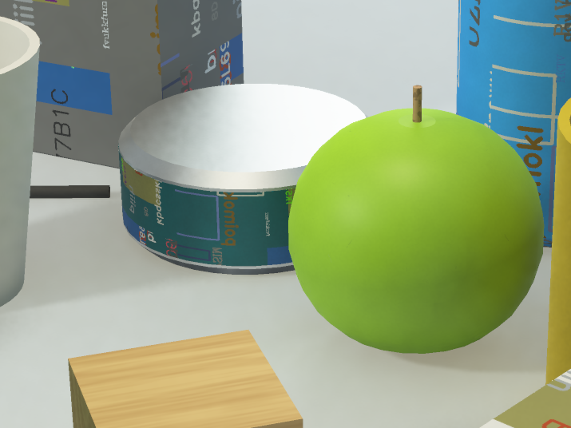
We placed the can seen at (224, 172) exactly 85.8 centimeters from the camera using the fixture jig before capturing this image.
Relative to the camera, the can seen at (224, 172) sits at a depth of 85.8 centimeters.
